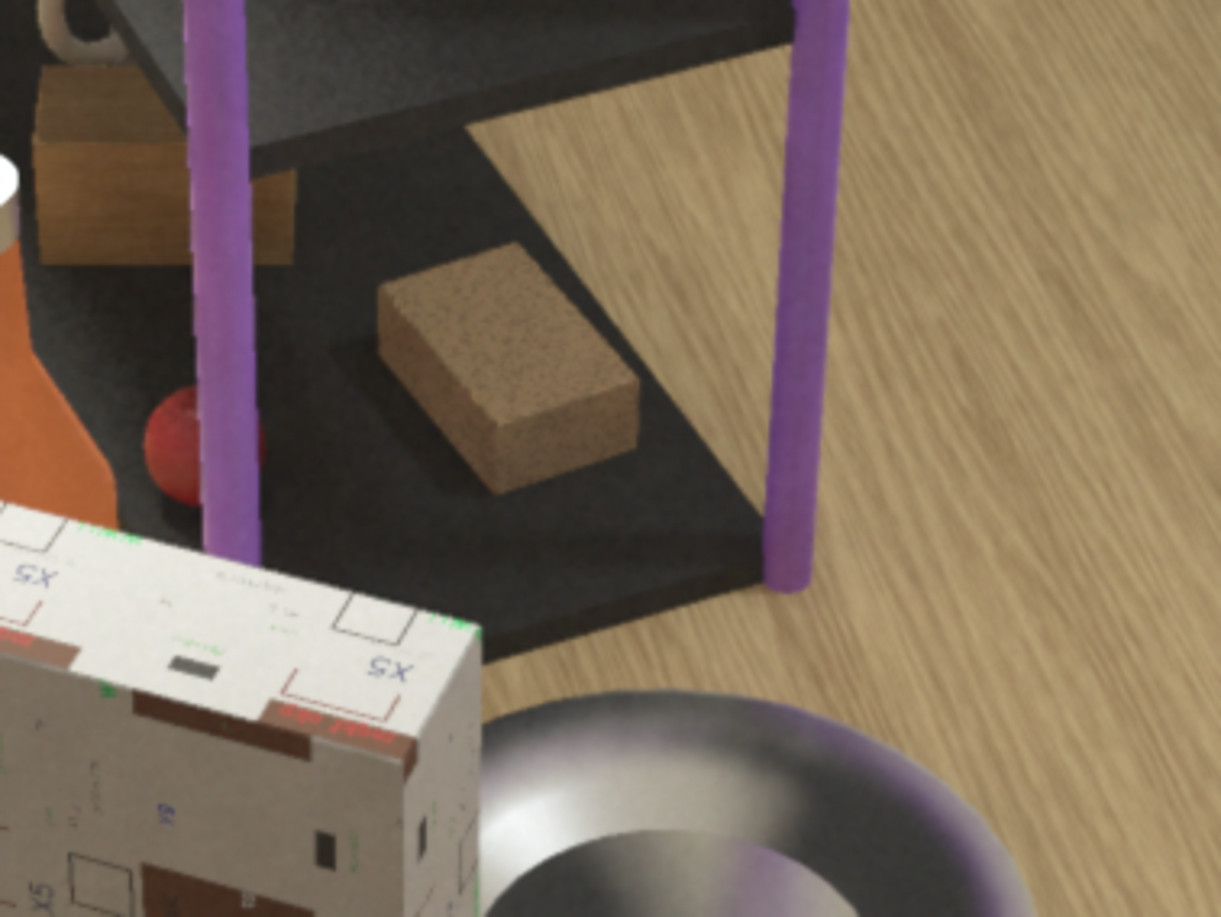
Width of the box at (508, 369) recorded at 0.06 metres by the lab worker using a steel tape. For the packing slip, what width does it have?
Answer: 0.06 metres.
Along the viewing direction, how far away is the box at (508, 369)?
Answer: About 1.47 metres.
